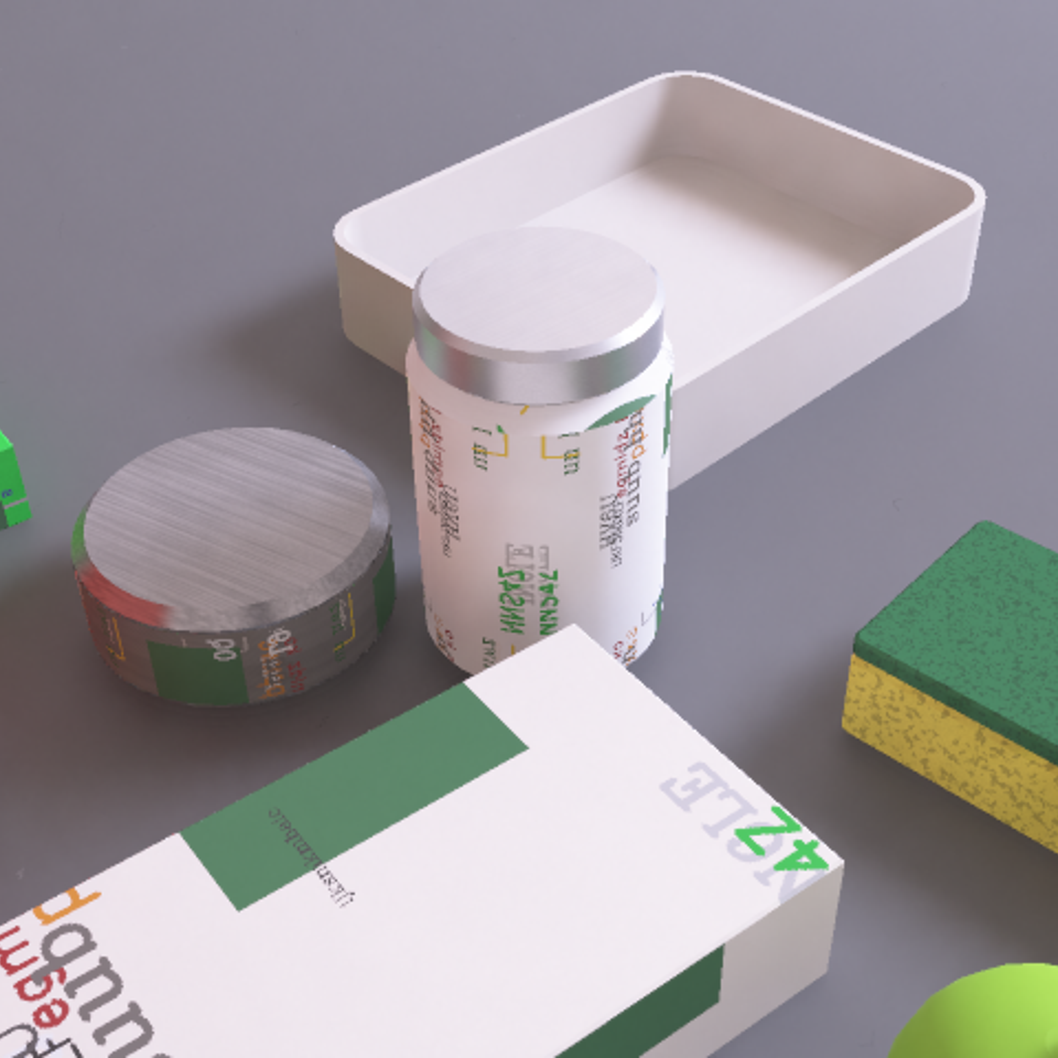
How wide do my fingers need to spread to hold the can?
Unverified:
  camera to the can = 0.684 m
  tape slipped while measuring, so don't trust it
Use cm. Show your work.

Distance ≈ 43.4 cm
Endpoints: (79, 584), (390, 549)
Size in the image = √((390 − 79)² + (584 − 549)²) = 313 px
Focal length ≈ 1660 px
Actual size = distance × size in the image ÷ focal length = 43.4 × 313 ÷ 1660 = 8.2 cm
